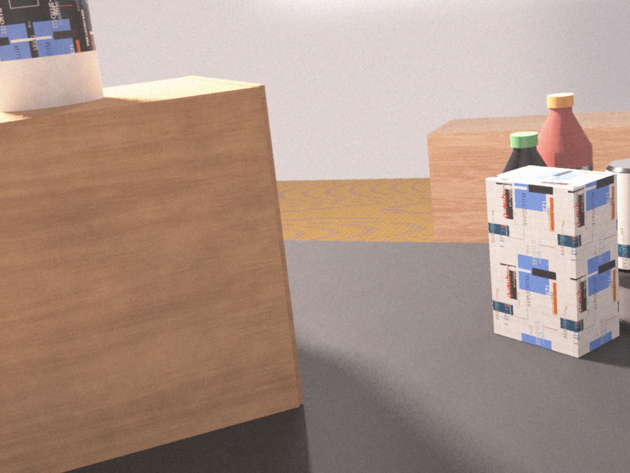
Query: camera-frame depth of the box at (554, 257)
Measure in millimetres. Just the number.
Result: 745
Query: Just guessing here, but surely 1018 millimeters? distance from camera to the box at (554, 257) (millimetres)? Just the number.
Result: 745
